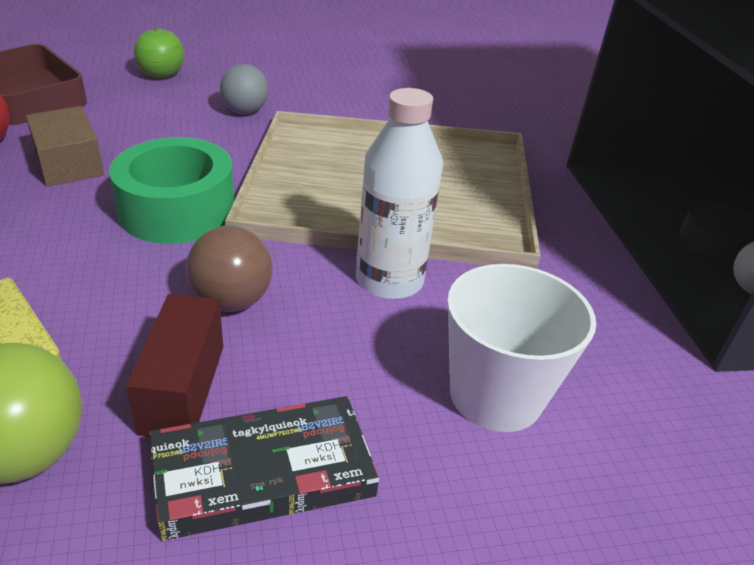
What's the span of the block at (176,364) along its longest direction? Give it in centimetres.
approximately 9.6cm

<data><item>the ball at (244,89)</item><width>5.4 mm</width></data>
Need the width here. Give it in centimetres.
That 5.4 mm doesn't fit this picture. I'd estimate 5.4cm.

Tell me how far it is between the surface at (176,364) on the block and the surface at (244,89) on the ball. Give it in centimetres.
approximately 43.8cm

